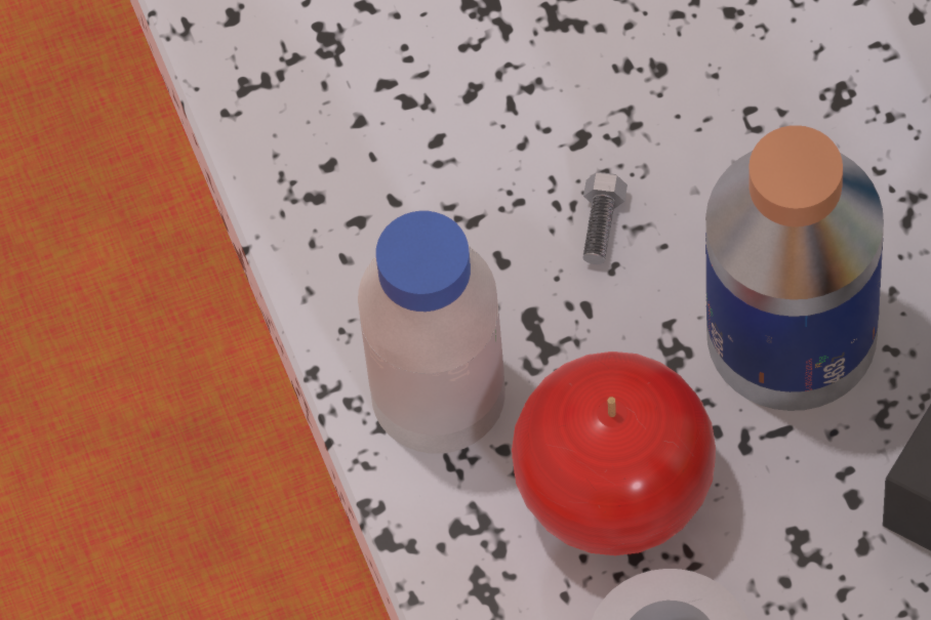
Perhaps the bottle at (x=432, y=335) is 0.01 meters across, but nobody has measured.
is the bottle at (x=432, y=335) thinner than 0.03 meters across no
